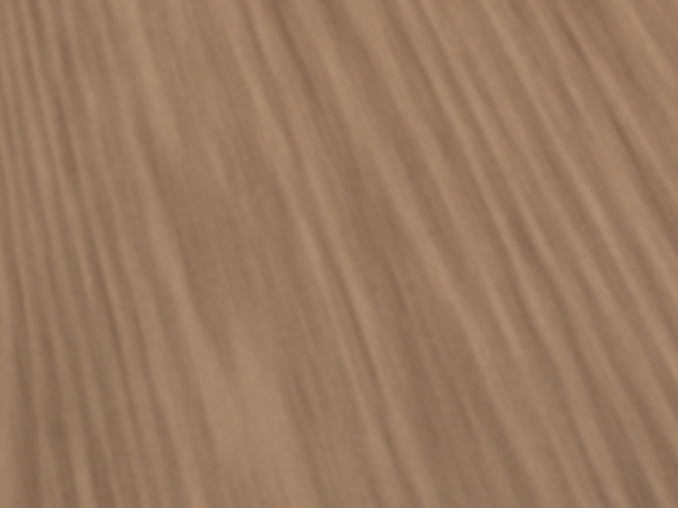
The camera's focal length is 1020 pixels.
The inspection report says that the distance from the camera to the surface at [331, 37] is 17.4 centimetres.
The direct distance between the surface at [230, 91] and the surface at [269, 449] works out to 6 centimetres.
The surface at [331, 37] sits 17.4 centimetres from the camera.
